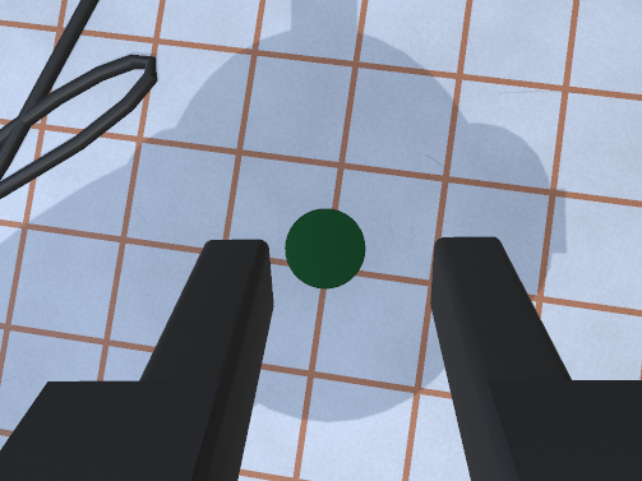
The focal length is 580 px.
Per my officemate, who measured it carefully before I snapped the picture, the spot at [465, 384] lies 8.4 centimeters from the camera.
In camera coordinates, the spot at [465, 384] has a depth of 8.4 centimeters.
